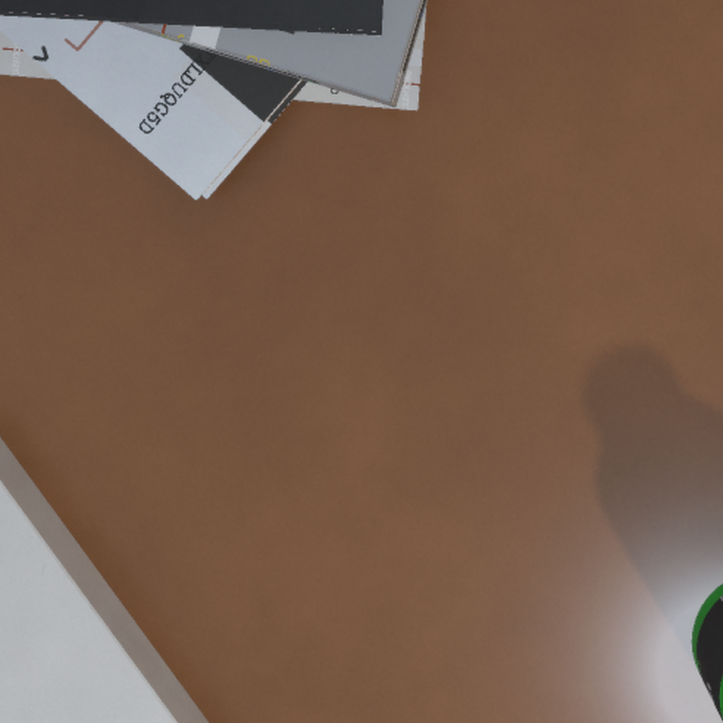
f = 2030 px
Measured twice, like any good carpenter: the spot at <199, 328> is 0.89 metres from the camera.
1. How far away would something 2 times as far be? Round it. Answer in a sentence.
Going by the figure you gave, it's 1.78 metres.
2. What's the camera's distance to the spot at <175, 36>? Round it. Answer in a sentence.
The range from the camera to the spot at <175, 36> is 0.76 metres.
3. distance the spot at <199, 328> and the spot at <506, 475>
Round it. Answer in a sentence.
Measured in 3D, the distance from the spot at <199, 328> to the spot at <506, 475> is 0.15 metres.
